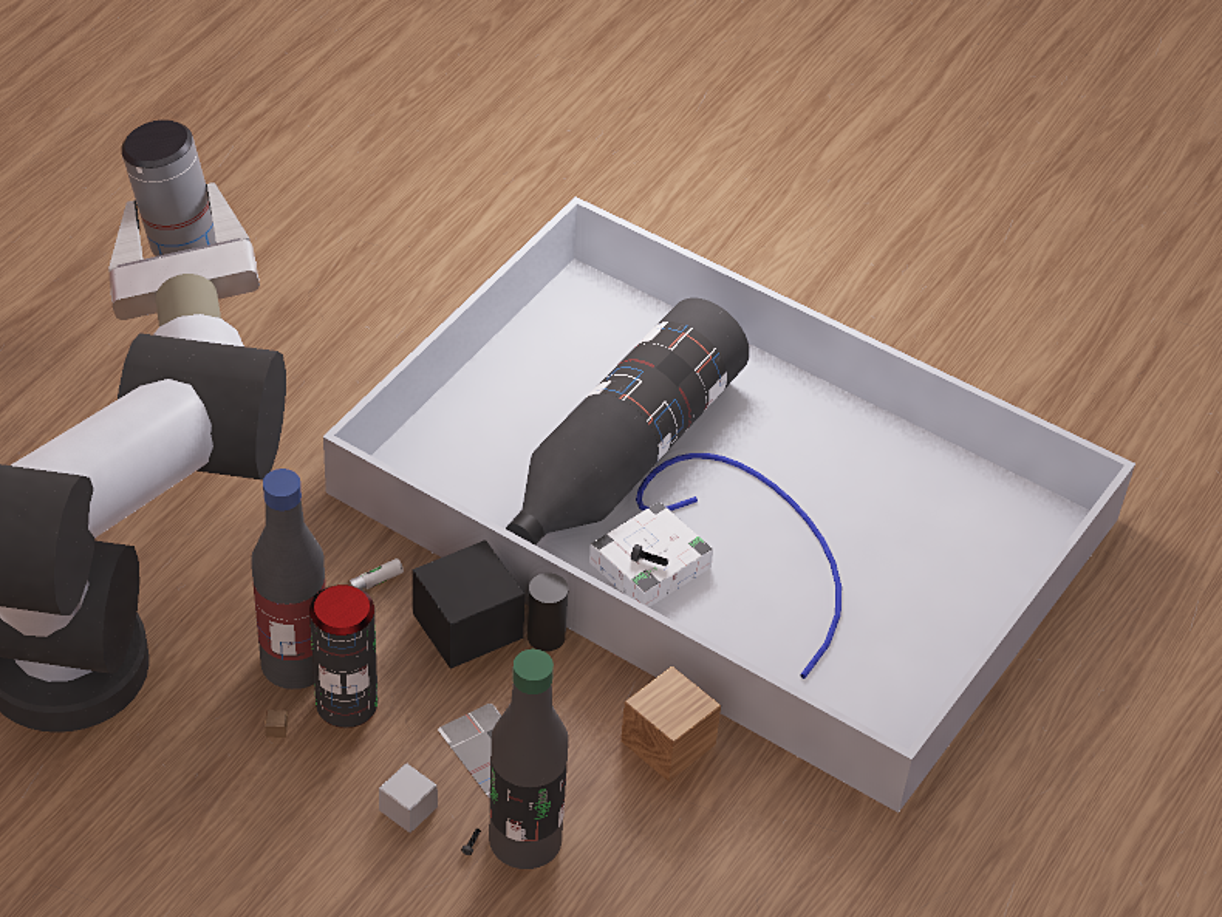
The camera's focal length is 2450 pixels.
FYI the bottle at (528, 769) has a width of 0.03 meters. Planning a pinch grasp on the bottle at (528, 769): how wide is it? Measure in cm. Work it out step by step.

Physical size = 3.0 cm (from the question)
There's nothing to calculate: the width is 3.0 cm.
